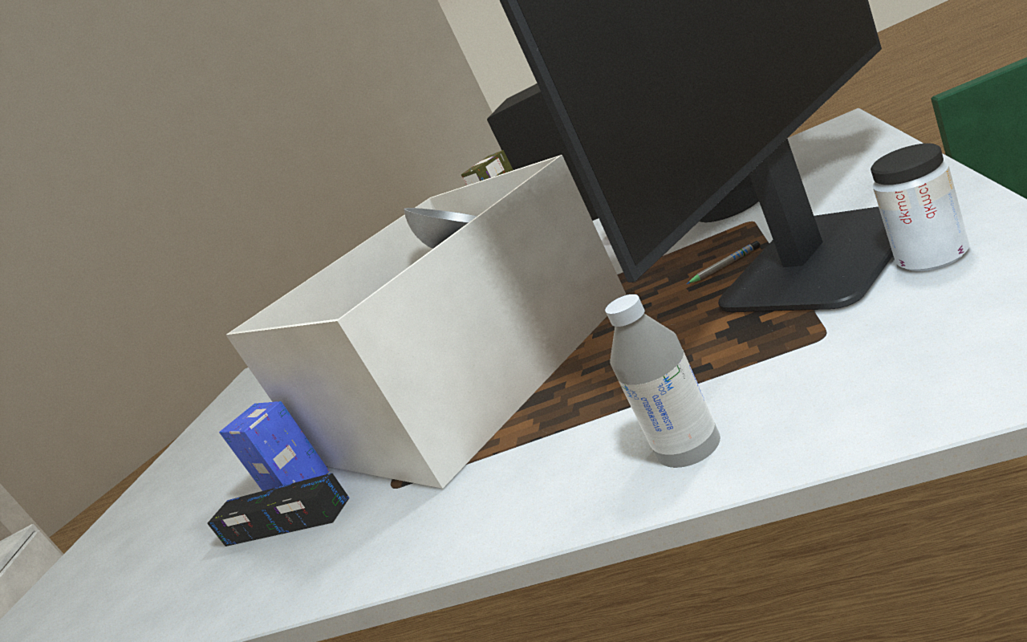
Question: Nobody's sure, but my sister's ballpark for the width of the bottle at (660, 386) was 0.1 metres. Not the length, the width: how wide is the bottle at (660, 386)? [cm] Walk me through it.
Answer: Depth ≈ 60.1 cm
Endpoints: (626, 395), (689, 365)
Apparent size = √((689 - 626)² + (395 - 365)²) = 70 px
Focal length ≈ 710 px
Actual size = depth × apparent size / focal length = 60.1 × 70 / 710 = 5.9 cm
